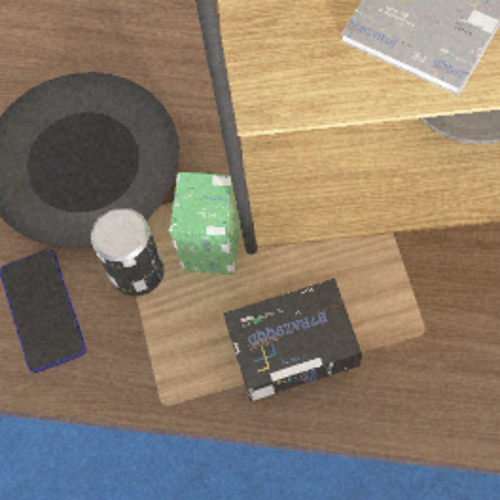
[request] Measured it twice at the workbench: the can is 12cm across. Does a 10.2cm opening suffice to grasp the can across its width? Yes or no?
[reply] No
